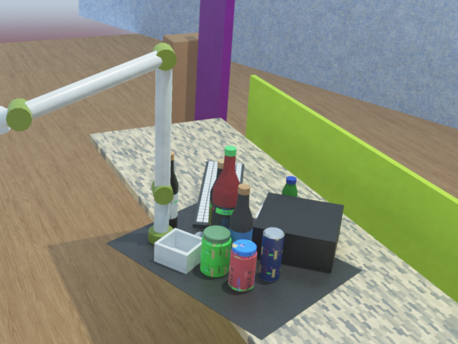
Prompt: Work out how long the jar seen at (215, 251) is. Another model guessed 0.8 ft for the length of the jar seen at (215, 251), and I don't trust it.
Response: around 0.4 ft

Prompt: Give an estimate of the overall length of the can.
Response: around 0.5 ft

